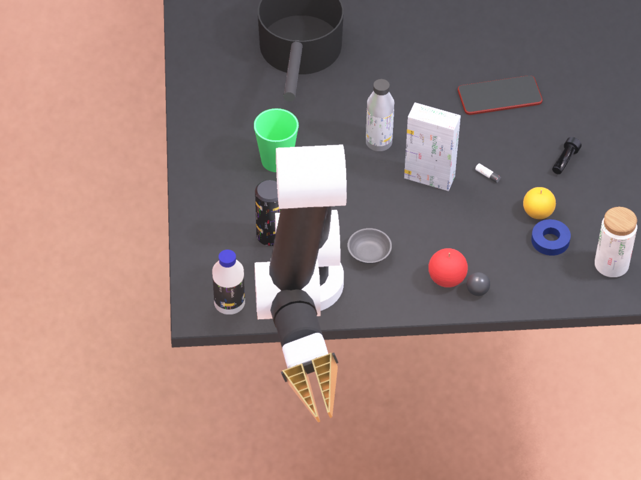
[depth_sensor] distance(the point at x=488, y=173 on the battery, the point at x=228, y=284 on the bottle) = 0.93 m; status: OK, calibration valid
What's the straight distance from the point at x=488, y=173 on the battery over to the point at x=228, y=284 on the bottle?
0.93 m
